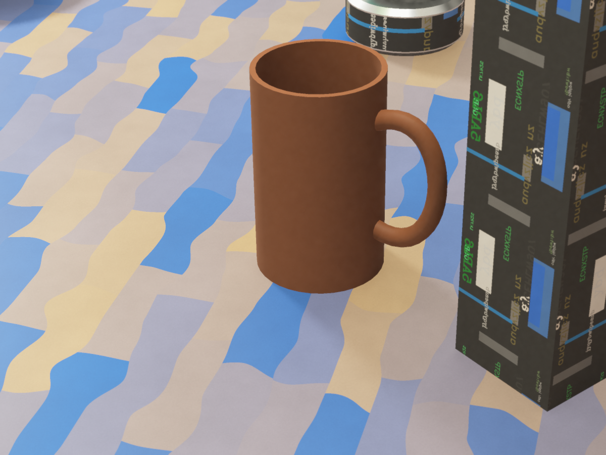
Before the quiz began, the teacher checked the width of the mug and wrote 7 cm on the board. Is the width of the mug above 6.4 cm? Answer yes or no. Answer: Yes.
